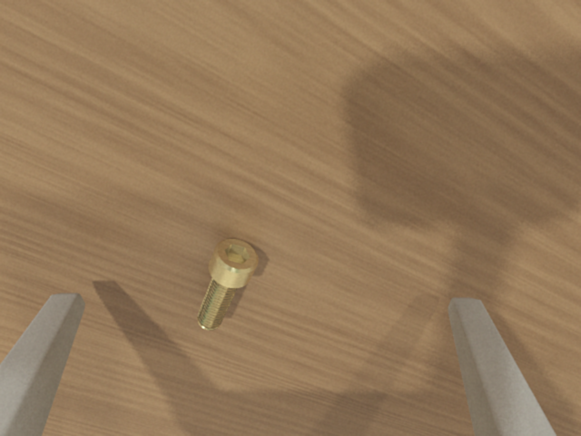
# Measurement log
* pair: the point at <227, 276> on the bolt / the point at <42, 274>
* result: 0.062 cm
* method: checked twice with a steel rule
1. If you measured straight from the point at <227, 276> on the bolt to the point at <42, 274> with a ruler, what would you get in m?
About 0.062 m, going by the photo. Is 0.062 cm a typo?
